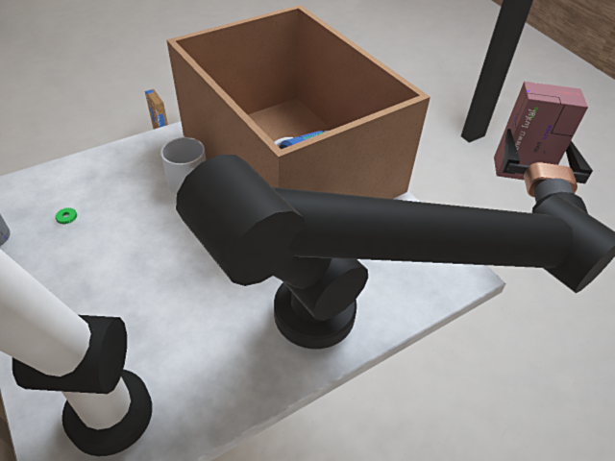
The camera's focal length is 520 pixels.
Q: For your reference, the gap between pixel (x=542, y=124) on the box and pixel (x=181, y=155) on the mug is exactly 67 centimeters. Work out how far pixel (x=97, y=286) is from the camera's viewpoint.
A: around 85.4 centimeters
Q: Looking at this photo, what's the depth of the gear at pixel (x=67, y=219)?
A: around 94.3 centimeters
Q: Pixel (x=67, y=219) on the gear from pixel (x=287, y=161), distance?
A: around 44.9 centimeters
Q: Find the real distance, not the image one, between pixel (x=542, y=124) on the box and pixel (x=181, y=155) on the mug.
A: 67 centimeters
